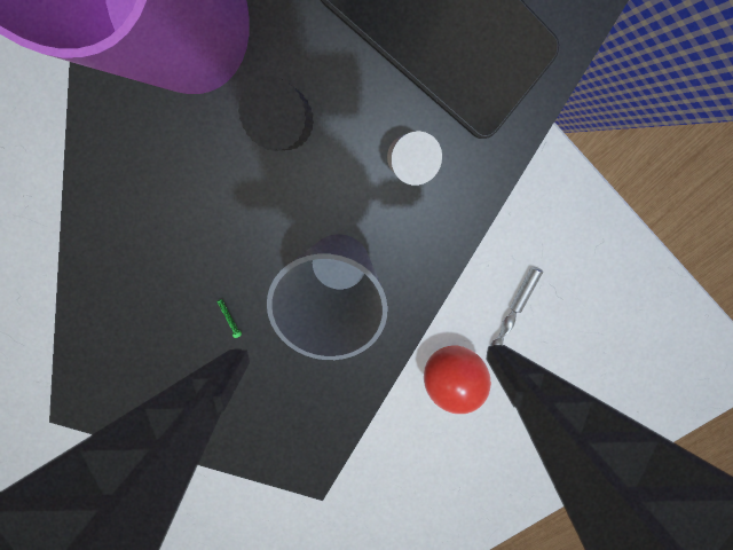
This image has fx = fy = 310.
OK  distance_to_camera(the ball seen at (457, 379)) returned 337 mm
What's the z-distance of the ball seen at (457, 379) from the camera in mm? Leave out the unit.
337
